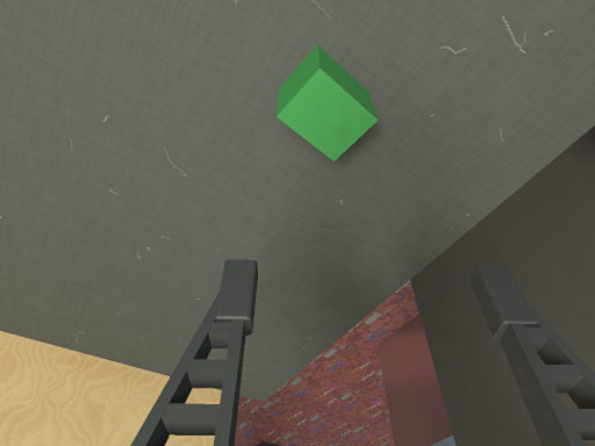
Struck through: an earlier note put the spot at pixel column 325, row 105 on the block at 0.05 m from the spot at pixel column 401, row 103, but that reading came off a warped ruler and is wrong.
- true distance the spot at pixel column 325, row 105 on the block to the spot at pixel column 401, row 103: 0.06 m
